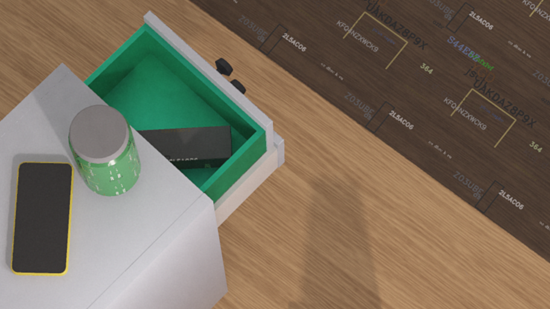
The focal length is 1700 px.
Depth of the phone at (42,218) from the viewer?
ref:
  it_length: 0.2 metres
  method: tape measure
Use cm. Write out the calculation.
Physical size ≈ 20.0 cm (your figure)
Opposite edges: (38, 275), (45, 161)
Size in pixels = √((45 − 38)² + (275 − 161)²) = 114 px
Distance = focal length × physical size ÷ size in pixels = 1700 × 20.0 ÷ 114 = 298.2 cm
